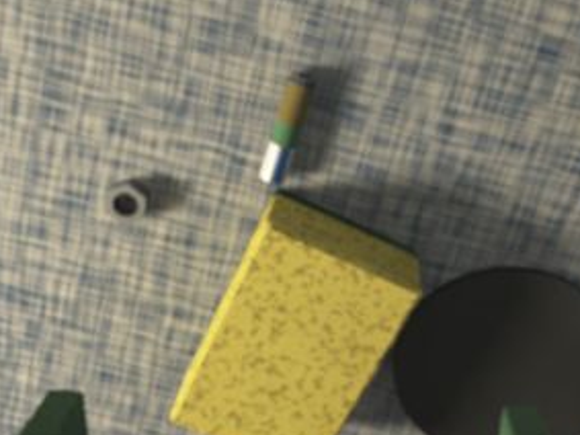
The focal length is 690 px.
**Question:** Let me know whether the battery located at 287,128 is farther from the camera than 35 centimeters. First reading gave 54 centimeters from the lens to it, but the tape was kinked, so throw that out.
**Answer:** No.

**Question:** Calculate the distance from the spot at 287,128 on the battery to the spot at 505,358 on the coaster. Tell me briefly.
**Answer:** I'd say 14 centimeters.

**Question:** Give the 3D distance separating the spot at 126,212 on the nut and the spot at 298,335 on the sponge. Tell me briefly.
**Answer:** My estimate is 9 centimeters.

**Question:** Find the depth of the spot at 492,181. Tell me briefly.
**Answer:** The camera is 27 centimeters from the spot at 492,181.

